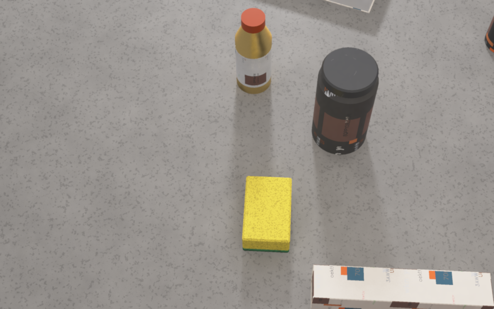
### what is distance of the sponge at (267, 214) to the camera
~0.825 metres.

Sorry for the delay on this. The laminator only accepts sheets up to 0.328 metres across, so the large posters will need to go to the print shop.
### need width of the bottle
~0.046 metres.

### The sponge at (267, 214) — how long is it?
~0.09 metres.

